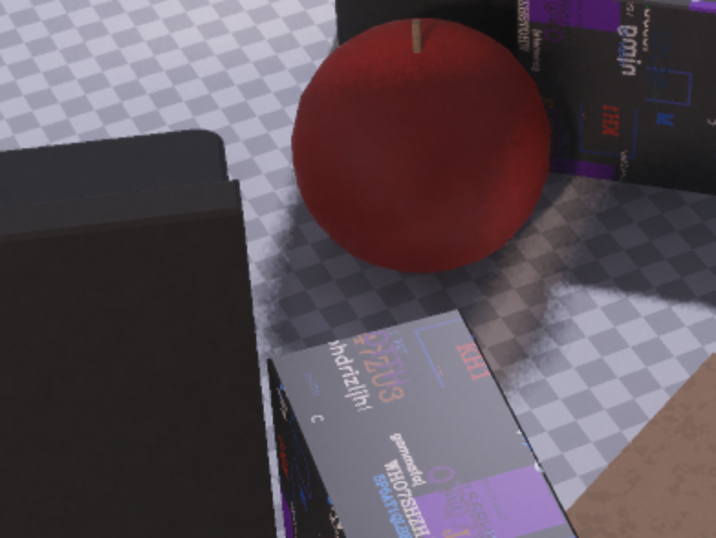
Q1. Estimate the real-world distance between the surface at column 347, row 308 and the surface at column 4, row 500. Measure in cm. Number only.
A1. 20.1

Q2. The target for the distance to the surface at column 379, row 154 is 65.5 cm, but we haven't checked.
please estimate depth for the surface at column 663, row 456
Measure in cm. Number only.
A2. 58.3

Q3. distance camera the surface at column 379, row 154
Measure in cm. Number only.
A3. 62.5

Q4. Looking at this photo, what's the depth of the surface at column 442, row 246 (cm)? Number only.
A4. 63.8

